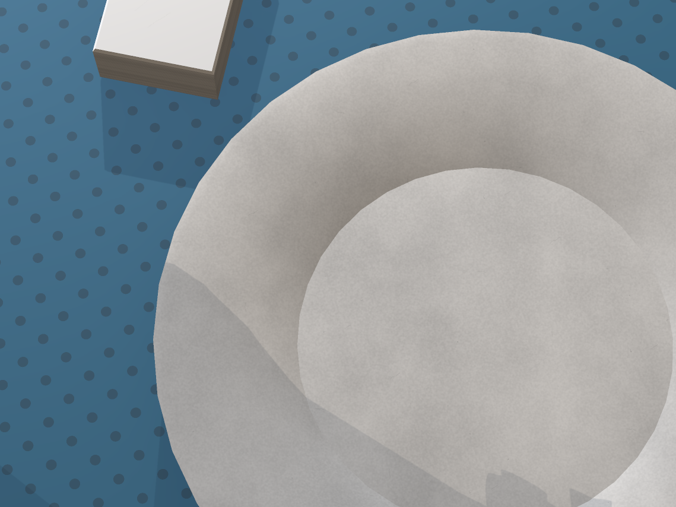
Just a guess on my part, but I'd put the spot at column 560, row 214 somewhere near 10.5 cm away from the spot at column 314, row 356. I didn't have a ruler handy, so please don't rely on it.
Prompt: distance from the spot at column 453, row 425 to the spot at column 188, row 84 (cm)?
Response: Roughly 14.5 cm in a straight line.

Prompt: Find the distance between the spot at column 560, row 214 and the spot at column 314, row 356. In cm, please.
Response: Somewhere around 9.4 cm.

